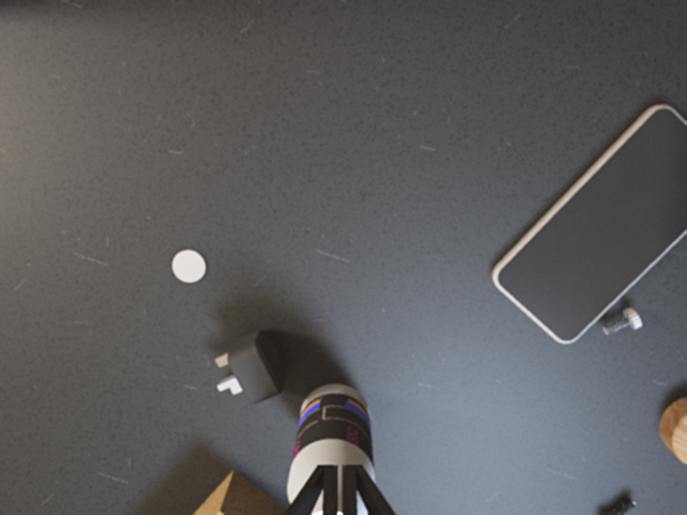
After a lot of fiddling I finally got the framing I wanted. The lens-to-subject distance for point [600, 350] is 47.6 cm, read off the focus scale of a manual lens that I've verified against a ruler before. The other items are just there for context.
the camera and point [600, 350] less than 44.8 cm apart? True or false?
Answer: false
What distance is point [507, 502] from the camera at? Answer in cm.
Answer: 50.5 cm
